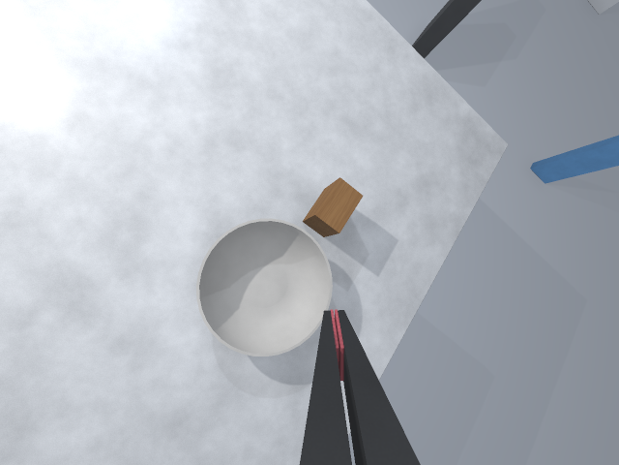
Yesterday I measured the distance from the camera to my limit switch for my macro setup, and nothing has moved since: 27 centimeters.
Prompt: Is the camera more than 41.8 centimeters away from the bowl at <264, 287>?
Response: no

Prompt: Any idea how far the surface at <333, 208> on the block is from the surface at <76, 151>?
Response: 29.7 centimeters

